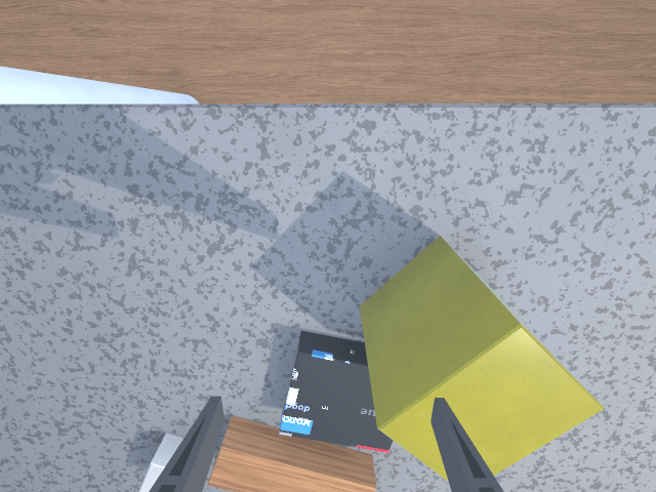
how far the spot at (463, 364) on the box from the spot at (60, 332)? approx 257 mm
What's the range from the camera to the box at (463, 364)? 124 mm from the camera.
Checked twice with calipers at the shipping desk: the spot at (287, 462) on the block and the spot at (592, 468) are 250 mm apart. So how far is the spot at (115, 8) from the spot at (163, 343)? 945 mm
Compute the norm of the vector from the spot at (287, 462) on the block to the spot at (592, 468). I get 250 mm.
